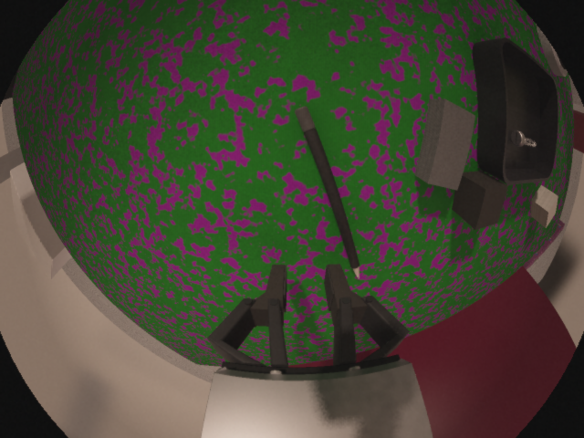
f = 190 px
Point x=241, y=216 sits 14.1 centimeters from the camera.
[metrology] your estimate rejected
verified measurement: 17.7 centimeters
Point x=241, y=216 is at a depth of 17.7 centimeters.
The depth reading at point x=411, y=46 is 9.2 centimeters.
